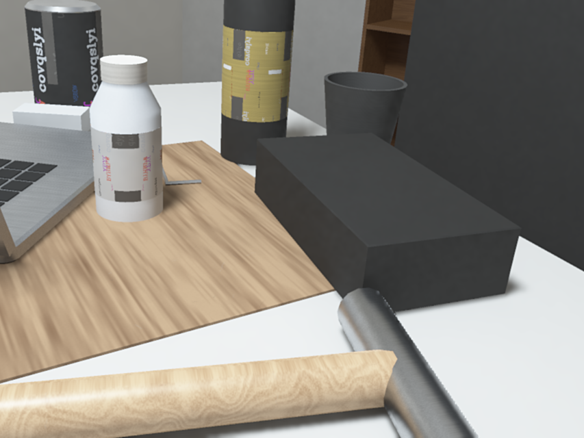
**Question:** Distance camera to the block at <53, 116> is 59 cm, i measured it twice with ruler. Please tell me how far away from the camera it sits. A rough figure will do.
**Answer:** According to the information above, 59 cm.

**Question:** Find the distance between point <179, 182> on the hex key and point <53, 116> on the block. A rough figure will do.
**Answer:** It comes to 17 cm.

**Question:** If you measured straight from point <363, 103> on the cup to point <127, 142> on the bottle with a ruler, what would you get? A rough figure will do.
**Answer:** It comes to 20 cm.

